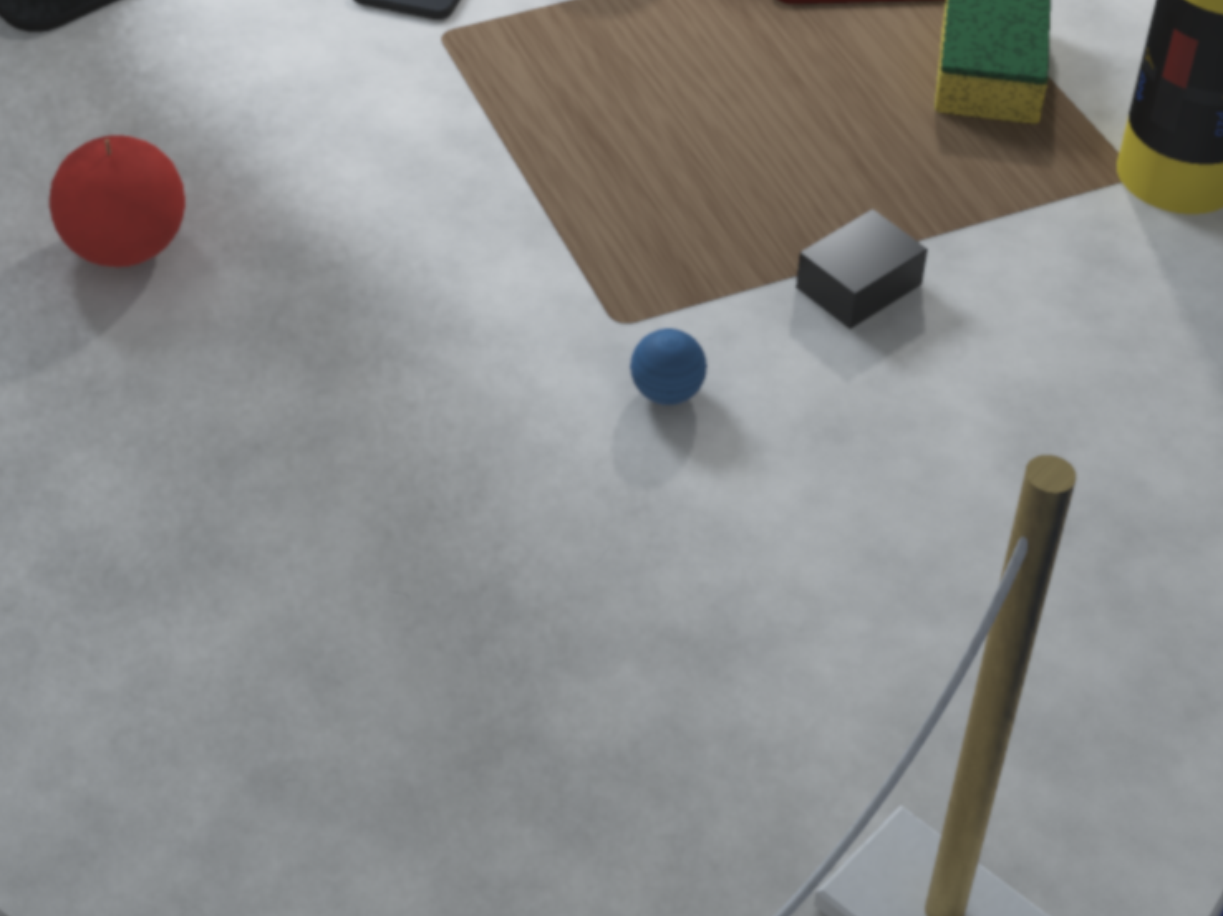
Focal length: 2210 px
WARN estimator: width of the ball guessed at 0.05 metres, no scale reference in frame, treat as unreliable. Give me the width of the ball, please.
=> Probably around 0.04 metres.
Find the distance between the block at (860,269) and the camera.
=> About 1.27 metres from the camera.
